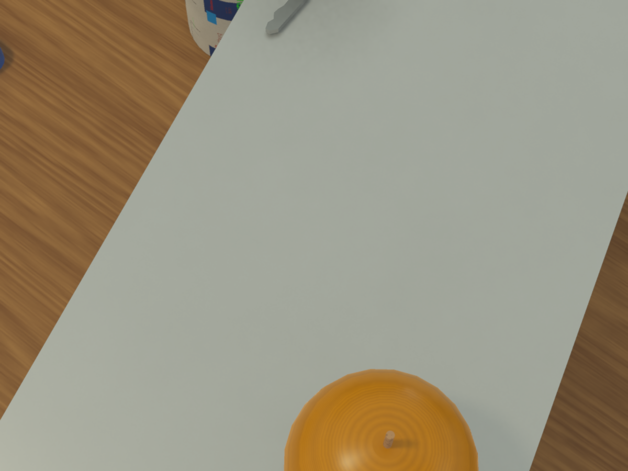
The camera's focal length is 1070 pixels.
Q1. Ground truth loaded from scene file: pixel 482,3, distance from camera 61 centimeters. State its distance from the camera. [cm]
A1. 61 centimeters

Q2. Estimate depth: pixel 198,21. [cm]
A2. Approx. 90 centimeters

